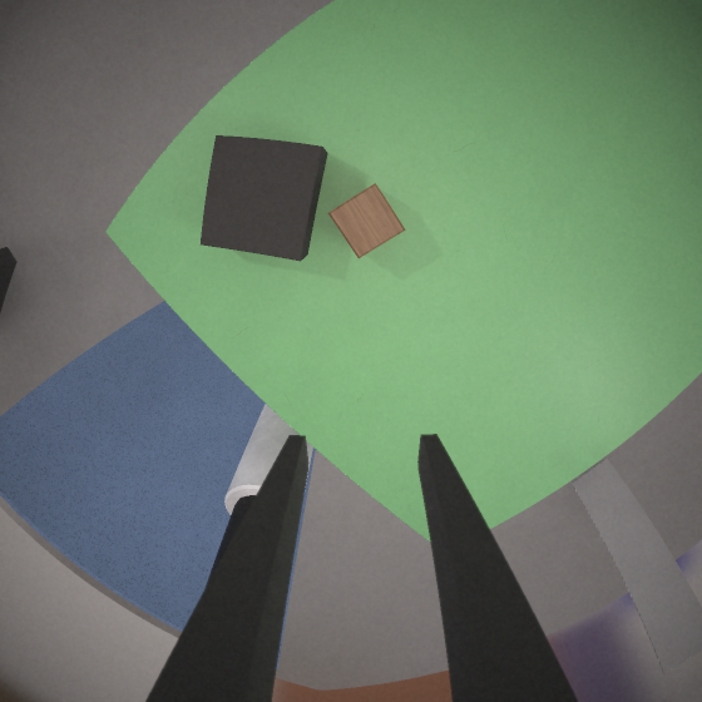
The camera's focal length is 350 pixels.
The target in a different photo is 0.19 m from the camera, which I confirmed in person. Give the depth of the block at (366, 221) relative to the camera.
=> 0.22 m
